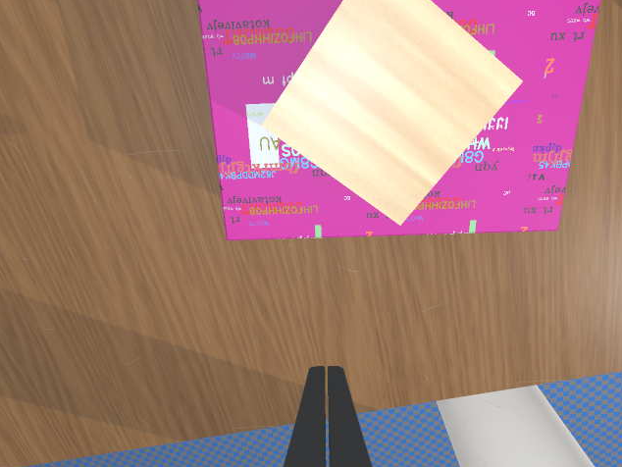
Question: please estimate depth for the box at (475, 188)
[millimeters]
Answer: 165 mm

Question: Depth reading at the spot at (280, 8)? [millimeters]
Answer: 143 mm

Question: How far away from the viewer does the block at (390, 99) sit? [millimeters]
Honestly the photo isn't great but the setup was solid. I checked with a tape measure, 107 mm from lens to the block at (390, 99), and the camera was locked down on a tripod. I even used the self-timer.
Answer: 107 mm

